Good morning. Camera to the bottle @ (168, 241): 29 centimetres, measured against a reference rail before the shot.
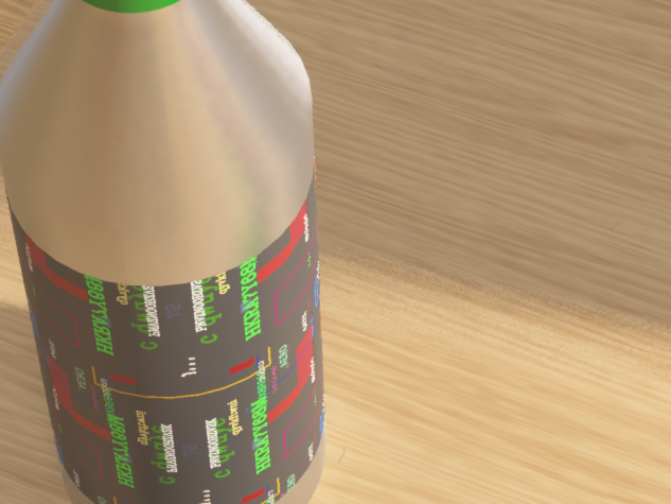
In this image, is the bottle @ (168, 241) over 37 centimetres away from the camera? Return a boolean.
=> False
